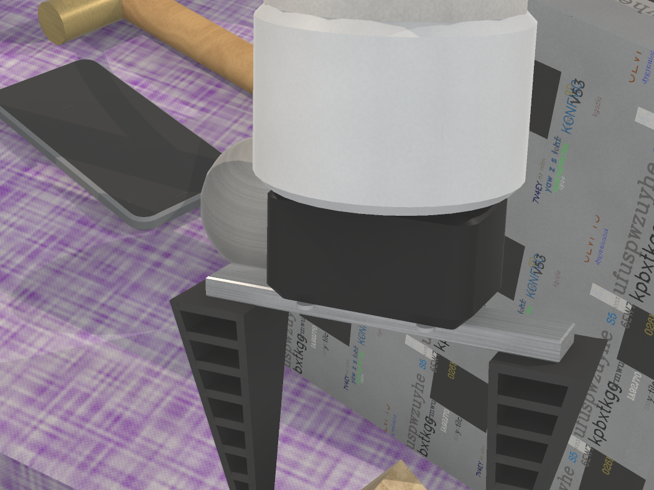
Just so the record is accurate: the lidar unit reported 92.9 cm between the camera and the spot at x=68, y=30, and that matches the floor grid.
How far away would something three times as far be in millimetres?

2787

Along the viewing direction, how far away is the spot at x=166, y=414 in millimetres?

663

